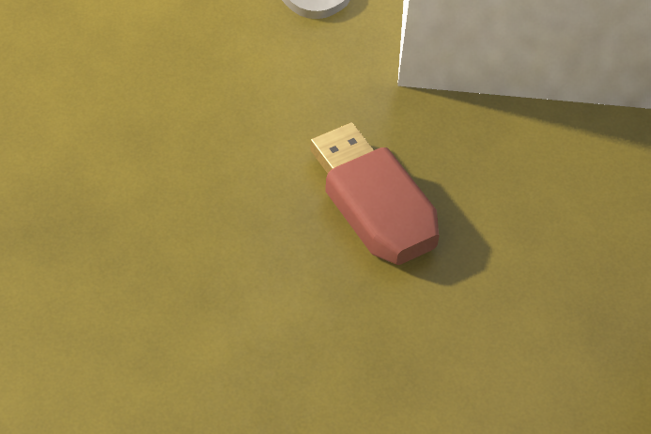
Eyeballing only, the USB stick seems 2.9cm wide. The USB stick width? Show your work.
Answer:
Depth: about 34.9 cm
Edges: (344, 215), (404, 170)
Size in pixels = sqrt((404 - 344)^2 + (215 - 170)^2) = 75 px
Focal length: about 1460 px
Physical size = depth * size in pixels / focal length = 34.9 * 75 / 1460 = 1.8 cm
